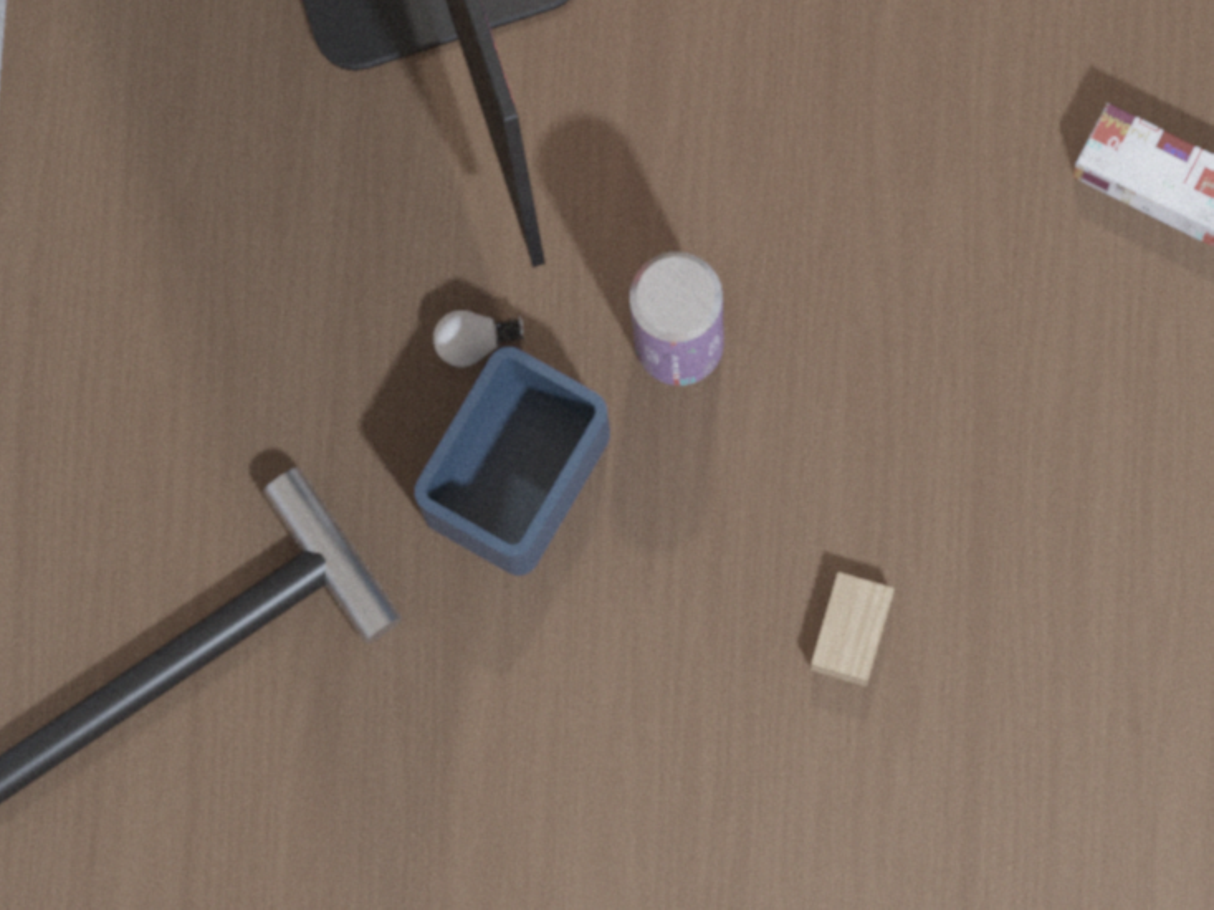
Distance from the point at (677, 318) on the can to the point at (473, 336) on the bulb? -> About 0.5 ft.
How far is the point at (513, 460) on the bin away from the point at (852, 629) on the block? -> About 0.7 ft.
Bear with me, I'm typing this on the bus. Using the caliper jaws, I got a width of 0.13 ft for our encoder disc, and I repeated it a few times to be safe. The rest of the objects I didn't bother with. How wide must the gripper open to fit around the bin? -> About 0.3 ft.
